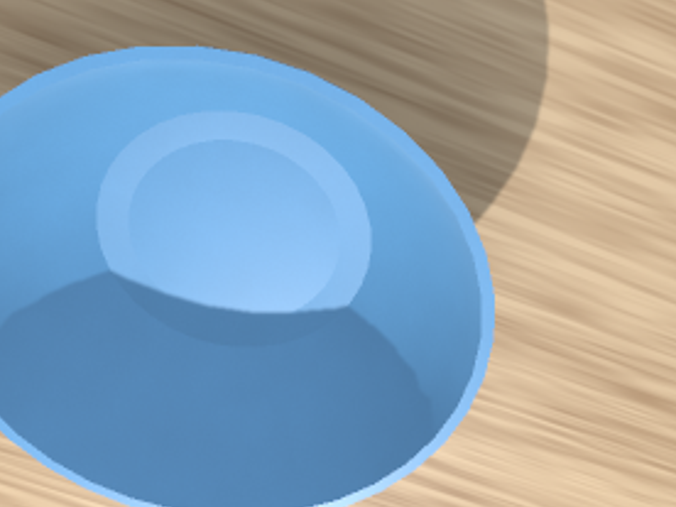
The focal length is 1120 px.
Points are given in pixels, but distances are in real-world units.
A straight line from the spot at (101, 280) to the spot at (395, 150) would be 0.097 meters long.
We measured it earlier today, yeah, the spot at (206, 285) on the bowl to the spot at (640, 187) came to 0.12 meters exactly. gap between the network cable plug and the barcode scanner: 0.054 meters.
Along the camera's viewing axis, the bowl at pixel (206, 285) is 0.311 meters out.
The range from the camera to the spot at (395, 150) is 0.257 meters.
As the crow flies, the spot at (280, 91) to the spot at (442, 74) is 0.041 meters.
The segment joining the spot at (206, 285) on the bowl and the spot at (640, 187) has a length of 0.12 meters.
